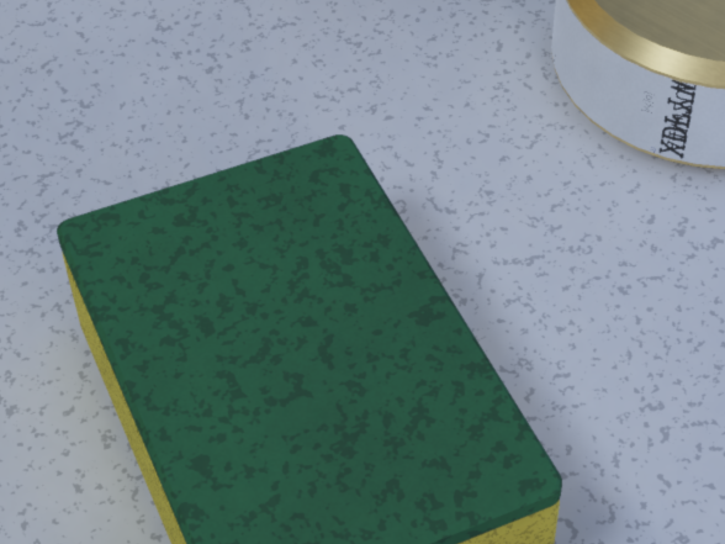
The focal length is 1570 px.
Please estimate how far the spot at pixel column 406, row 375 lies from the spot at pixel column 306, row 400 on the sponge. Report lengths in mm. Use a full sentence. As the crow flies, the spot at pixel column 306, row 400 on the sponge to the spot at pixel column 406, row 375 is 20 millimeters.
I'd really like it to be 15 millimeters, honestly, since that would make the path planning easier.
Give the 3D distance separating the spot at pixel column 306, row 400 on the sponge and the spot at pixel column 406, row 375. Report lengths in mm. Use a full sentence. The distance from the spot at pixel column 306, row 400 on the sponge to the spot at pixel column 406, row 375 is 20 millimeters.
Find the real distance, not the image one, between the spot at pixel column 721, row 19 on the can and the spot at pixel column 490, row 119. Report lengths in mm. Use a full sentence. The vector from the spot at pixel column 721, row 19 on the can to the spot at pixel column 490, row 119 has a length of 65 millimeters.
